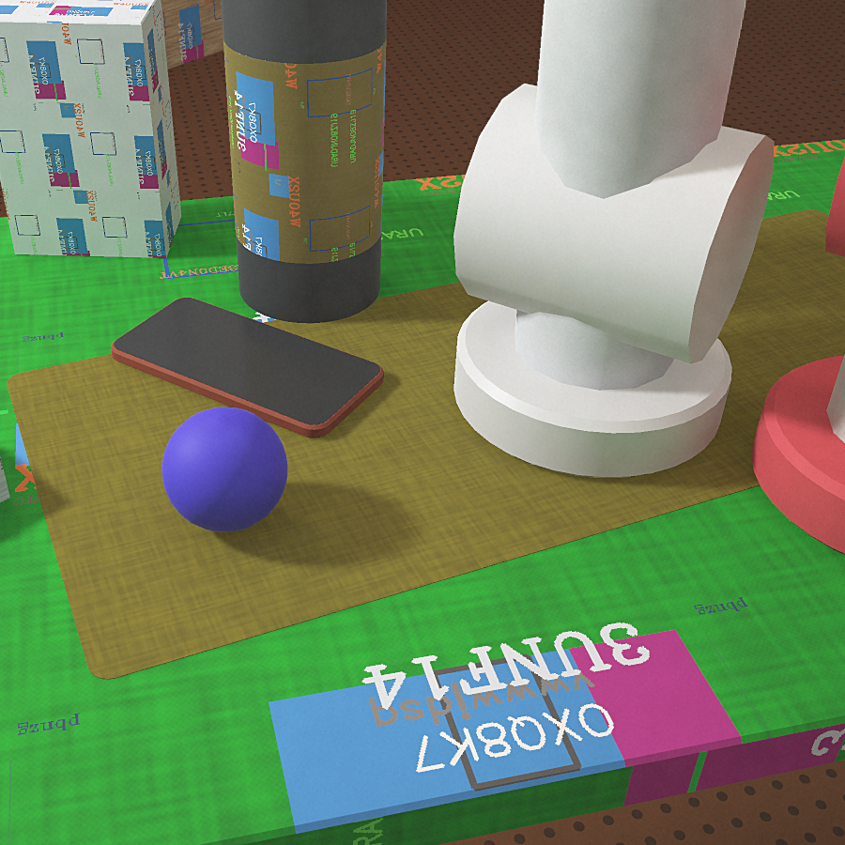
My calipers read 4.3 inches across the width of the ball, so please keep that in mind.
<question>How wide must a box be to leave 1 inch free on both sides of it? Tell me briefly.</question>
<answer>Going by the figure you gave, it's 6.3 inches.</answer>
